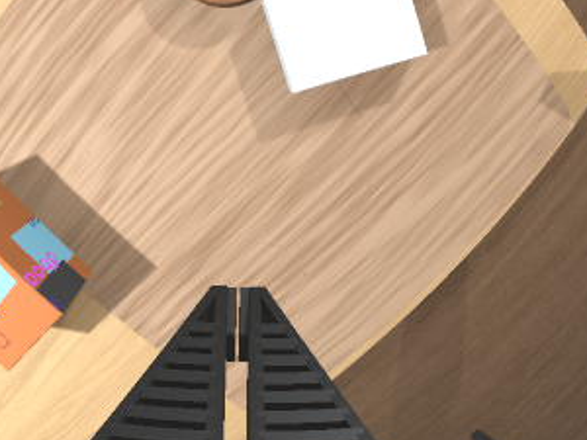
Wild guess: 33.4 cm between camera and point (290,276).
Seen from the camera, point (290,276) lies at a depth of 30.1 cm.
